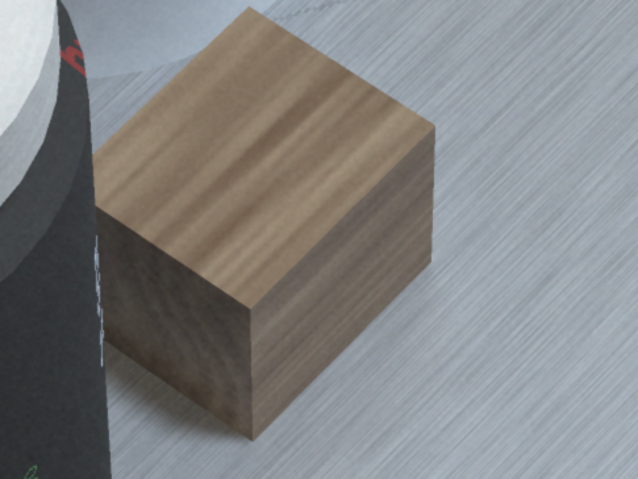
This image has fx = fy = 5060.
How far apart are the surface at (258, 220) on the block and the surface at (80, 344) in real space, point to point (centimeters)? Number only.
5.7
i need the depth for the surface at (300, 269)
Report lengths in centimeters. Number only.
61
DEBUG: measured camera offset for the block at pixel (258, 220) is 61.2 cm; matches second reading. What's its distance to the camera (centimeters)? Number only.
61.2
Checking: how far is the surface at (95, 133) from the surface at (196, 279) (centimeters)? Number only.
5.3
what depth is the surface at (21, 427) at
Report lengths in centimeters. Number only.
55.3
